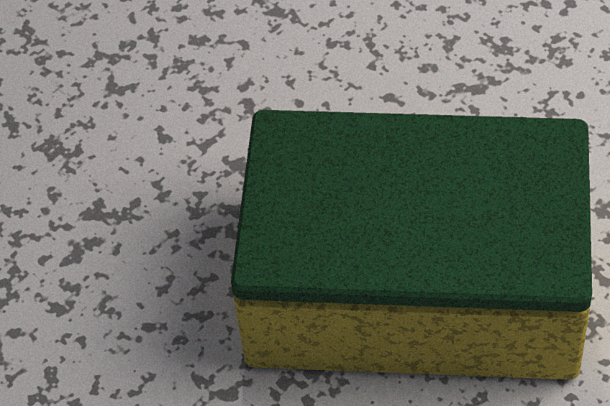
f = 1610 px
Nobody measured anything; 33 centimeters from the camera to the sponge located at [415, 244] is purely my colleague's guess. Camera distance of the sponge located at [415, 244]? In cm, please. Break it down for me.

Actual size ~ 8.8 cm
Opposite edges: (237, 237), (590, 249)
Size in pixels = sqrt((590 - 237)**2 + (249 - 237)**2) = 353 px
Distance from the camera = focal length * actual size / size in pixels = 1610 * 8.8 / 353 = 40.1 cm
